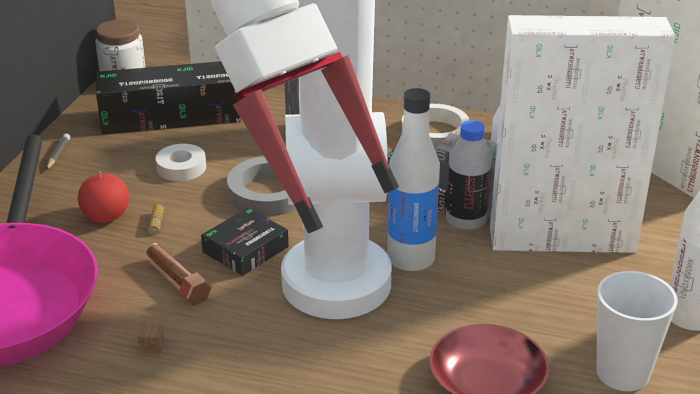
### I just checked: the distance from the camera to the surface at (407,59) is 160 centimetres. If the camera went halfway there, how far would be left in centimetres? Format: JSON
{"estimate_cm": 80}

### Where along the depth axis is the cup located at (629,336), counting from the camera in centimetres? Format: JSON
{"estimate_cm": 89.3}

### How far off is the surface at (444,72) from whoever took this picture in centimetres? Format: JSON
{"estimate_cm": 159.4}

